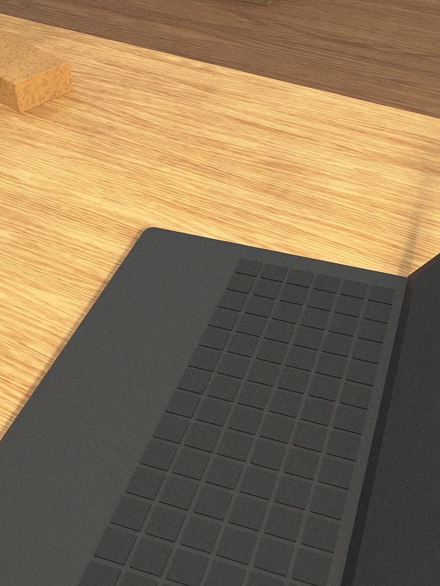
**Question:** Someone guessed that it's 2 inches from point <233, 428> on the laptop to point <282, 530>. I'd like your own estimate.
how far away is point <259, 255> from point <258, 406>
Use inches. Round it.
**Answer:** 6 inches.

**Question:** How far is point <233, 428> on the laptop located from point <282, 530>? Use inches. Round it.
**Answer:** 3 inches.

